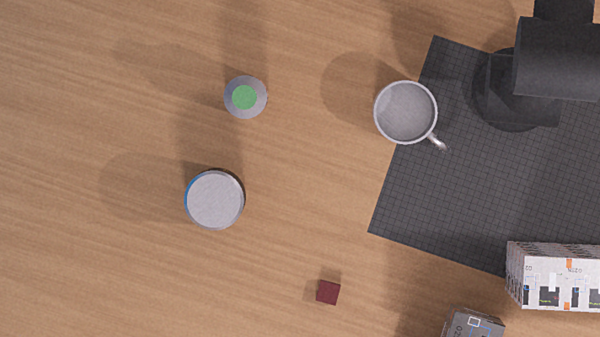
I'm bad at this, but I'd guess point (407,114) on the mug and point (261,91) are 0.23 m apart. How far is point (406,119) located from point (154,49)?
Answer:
0.33 m
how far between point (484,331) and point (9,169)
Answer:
0.64 m
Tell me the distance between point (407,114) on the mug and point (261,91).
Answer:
0.22 m
